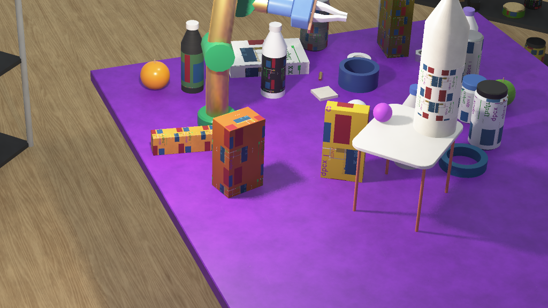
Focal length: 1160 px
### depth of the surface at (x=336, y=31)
476 centimetres

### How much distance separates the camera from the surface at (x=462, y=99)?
270 centimetres

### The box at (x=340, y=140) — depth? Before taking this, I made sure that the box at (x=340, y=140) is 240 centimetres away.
240 centimetres

